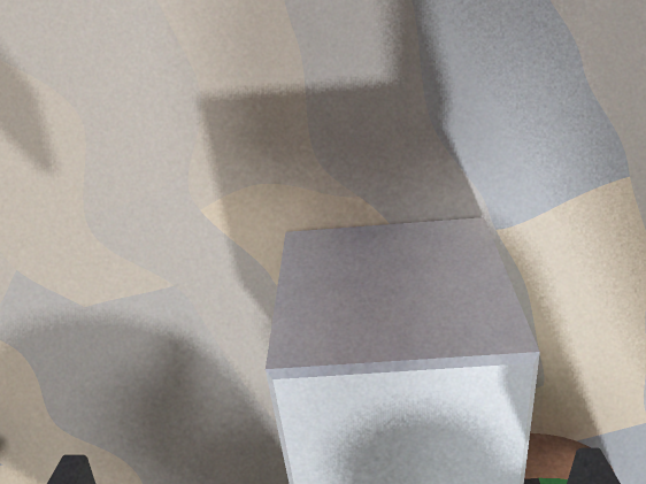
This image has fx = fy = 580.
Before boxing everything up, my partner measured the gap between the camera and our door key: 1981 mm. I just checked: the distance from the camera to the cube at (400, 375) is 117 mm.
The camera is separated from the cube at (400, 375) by 117 mm.
